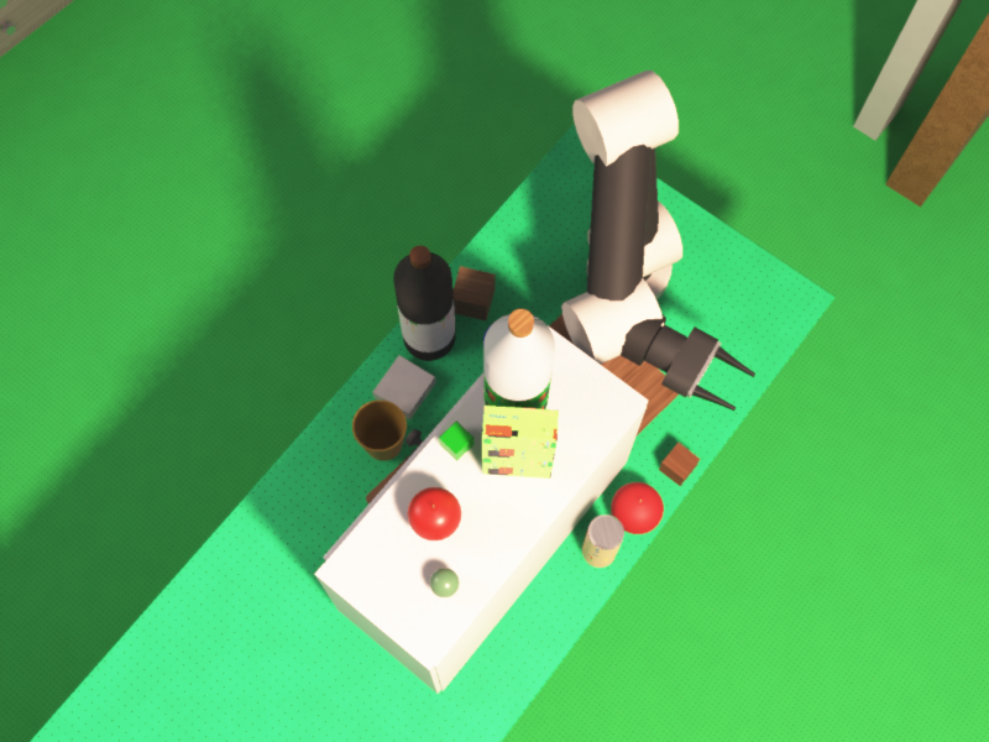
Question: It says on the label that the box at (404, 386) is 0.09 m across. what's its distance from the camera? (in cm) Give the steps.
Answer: Actual span = 9.0 cm (given)
Opposite edges: (386, 374), (423, 399)
Span in the image = √((423 - 386)² + (399 - 374)²) = 45 px
Focal length ≈ 1250 px
Distance = focal length × actual span / span in the image = 1250 × 9.0 / 45 = 250.0 cm
